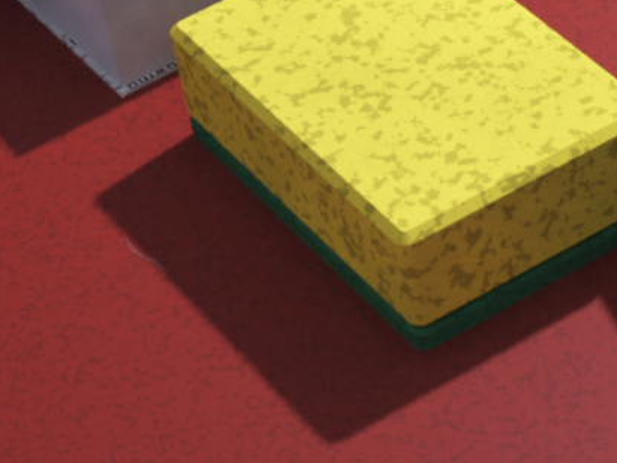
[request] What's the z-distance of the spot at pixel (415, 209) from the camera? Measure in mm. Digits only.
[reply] 589
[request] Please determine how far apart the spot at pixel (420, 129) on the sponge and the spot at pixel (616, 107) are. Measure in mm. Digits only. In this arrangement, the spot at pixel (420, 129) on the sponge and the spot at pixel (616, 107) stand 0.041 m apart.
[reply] 41
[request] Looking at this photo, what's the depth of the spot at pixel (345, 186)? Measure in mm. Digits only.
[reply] 598
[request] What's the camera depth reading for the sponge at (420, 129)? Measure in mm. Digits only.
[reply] 607
